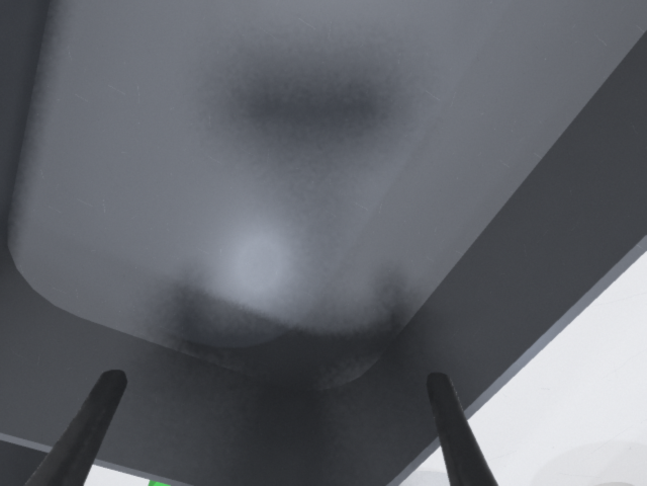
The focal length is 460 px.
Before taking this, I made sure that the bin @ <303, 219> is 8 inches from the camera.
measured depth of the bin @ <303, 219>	8 inches
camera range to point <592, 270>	6 inches
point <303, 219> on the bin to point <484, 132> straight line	3 inches
